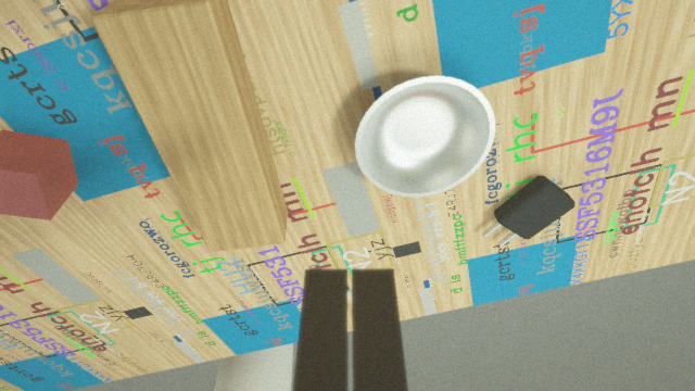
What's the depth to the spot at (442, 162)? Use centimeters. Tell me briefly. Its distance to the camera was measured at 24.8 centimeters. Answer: According to the information above, 24.8 centimeters.
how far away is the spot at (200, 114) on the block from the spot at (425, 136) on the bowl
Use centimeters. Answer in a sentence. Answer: I get 13.1 centimeters.
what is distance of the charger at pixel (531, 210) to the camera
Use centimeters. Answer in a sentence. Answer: It's 27.1 centimeters away.
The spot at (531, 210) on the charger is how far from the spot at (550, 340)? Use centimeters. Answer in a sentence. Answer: It comes to 201.3 centimeters.
